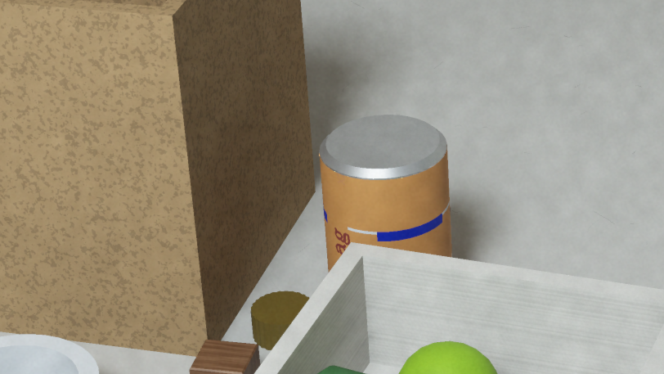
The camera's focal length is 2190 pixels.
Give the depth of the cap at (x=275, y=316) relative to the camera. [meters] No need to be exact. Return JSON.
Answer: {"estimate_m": 1.3}
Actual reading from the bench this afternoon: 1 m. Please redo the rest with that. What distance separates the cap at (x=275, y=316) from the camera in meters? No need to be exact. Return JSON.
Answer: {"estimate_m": 1}
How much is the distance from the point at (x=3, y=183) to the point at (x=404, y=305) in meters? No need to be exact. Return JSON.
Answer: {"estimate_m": 0.2}
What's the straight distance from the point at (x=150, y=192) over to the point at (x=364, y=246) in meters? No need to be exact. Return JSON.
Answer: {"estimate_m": 0.1}
